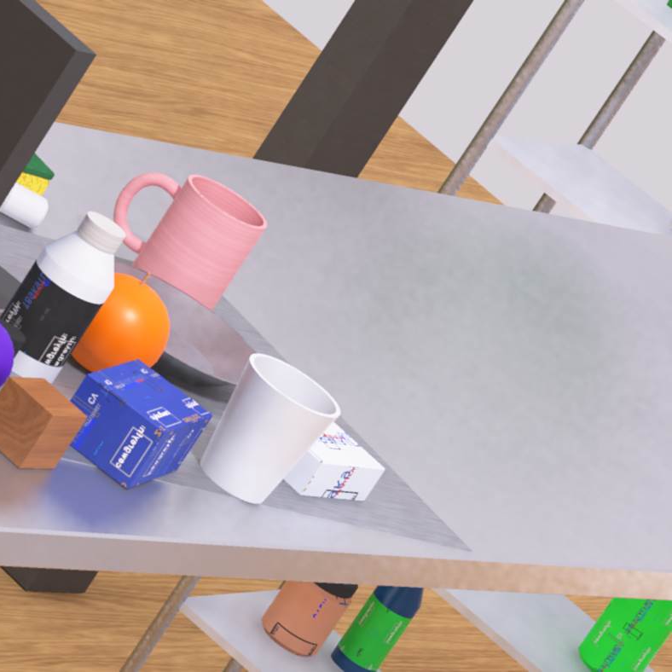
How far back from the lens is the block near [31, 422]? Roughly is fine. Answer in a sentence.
Relative to the camera, the block near [31, 422] sits at a depth of 3 metres.
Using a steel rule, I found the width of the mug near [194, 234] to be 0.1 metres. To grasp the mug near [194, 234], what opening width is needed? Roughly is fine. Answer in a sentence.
The width across the mug near [194, 234] works out to 0.1 metres.
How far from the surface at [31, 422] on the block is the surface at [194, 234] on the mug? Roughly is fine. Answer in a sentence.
The vector from the surface at [194, 234] on the mug to the surface at [31, 422] on the block has a length of 0.4 metres.
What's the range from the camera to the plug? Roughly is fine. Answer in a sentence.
The distance between the lens and the plug is 3.3 metres.
